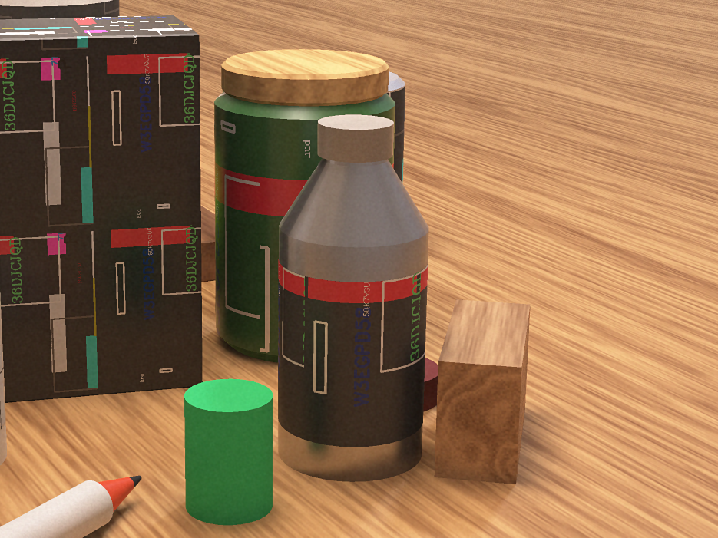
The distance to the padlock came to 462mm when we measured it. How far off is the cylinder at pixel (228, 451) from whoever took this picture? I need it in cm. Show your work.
Physical size ≈ 5.5 cm
Opposite edges: (228, 379), (228, 524)
Size in the image = 524 - 379 = 145 px
Focal length ≈ 1490 px
Depth = focal length × physical size / size in the image = 1490 × 5.5 / 145 = 56.5 cm
